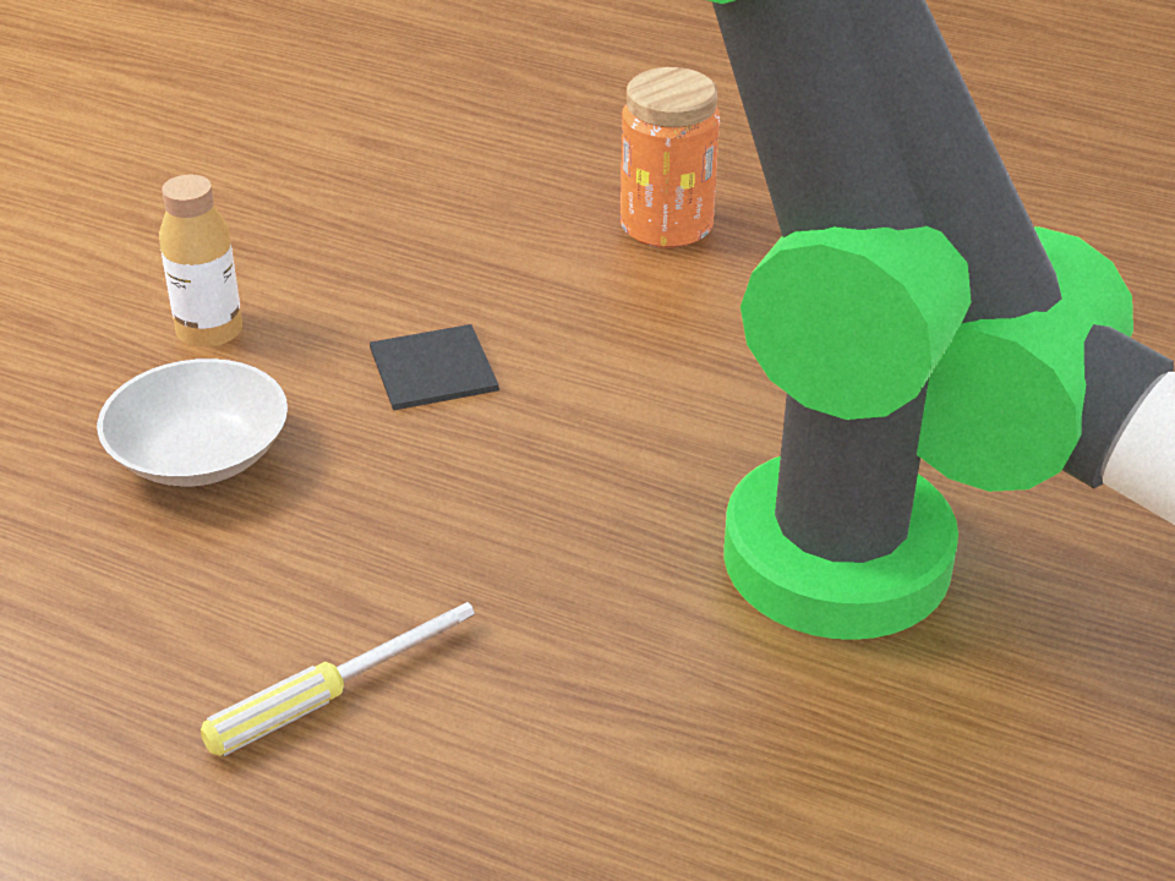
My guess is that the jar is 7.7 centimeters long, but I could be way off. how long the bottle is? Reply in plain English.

It's 11.3 centimeters long.

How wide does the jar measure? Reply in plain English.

6.4 centimeters or so.

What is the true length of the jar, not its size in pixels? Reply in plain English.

Somewhere around 12.3 centimeters.

